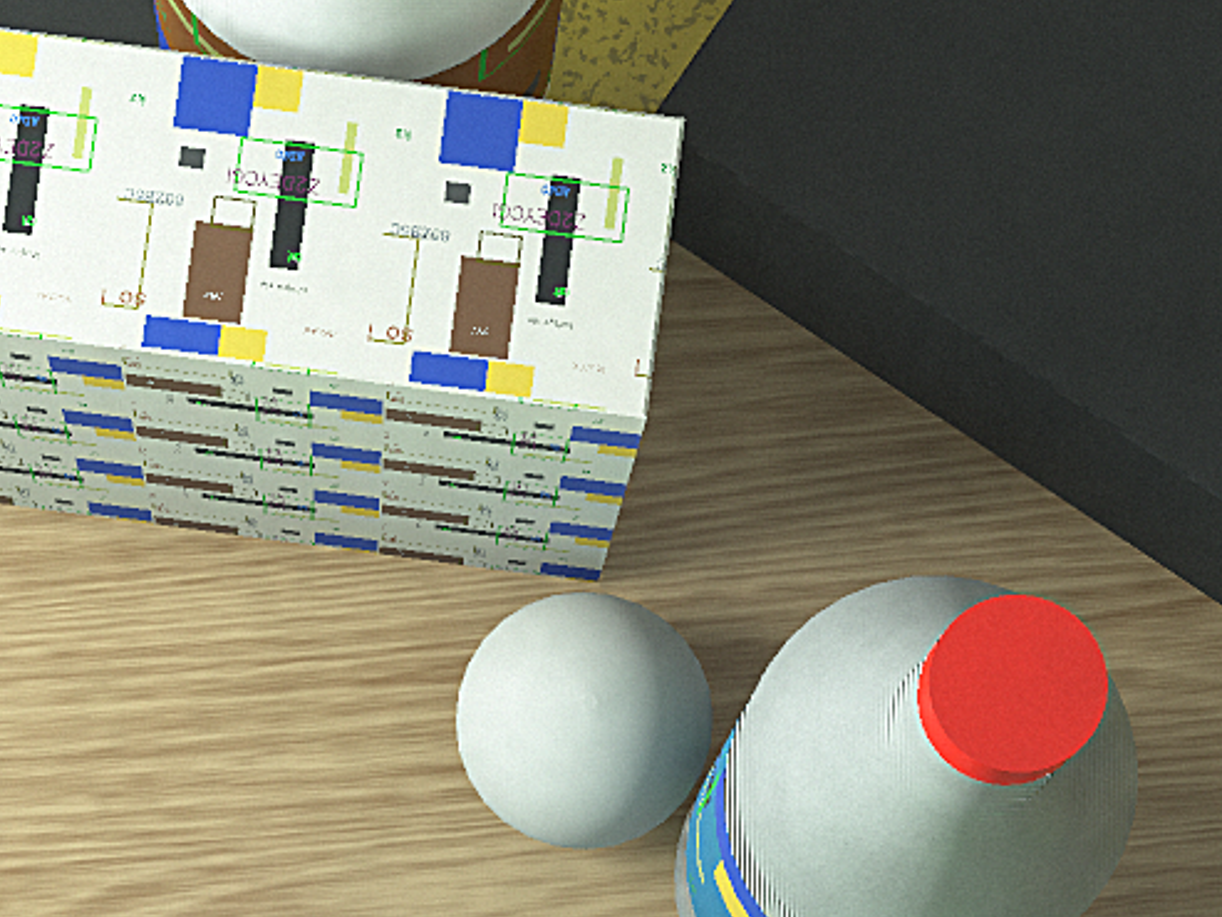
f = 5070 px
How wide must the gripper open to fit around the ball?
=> 0.056 m
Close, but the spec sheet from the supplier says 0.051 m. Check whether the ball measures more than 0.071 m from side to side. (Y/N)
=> N
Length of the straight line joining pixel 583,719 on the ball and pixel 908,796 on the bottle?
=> 0.176 m
